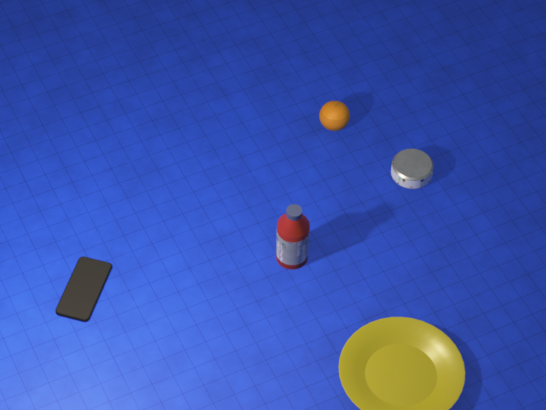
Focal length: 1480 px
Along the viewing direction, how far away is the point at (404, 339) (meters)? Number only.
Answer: 2.78
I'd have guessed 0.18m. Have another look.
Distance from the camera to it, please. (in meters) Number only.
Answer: 2.78
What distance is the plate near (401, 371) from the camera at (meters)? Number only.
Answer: 2.74
